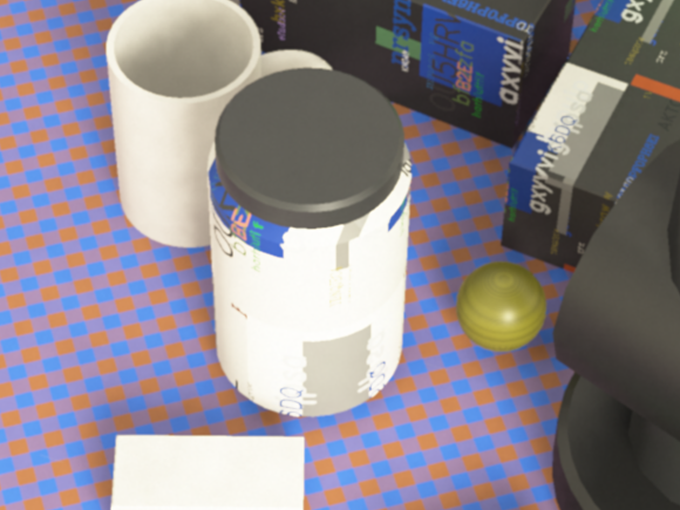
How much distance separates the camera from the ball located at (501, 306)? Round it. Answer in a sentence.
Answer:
The depth of the ball located at (501, 306) is 105 cm.
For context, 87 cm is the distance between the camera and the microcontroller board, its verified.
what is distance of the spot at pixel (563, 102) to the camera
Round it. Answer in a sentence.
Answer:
Measured from the camera, the spot at pixel (563, 102) is 109 cm away.
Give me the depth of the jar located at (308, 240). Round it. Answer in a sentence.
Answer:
The camera is separated from the jar located at (308, 240) by 96 cm.
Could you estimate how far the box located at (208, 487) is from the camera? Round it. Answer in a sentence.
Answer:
Relative to the camera, the box located at (208, 487) sits at a depth of 101 cm.
